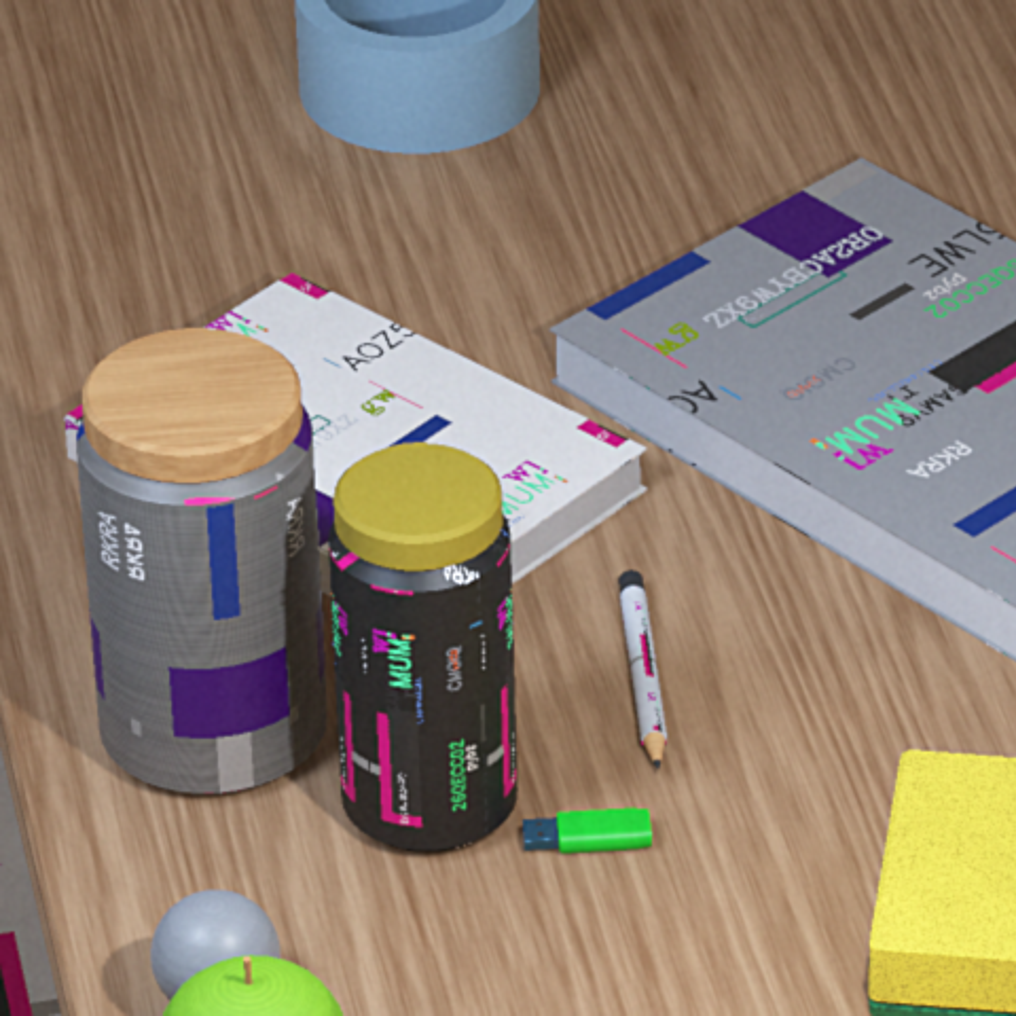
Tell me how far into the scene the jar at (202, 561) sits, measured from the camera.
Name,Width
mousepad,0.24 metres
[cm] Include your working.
True span: about 7.8 cm
Edges: (88, 569), (318, 554)
Apparent span = sqrt((318 - 88)^2 + (569 - 554)^2) = 230 px
Focal length: about 6080 px
Depth = focal length * true span / apparent span = 6080 * 7.8 / 230 = 206.2 cm
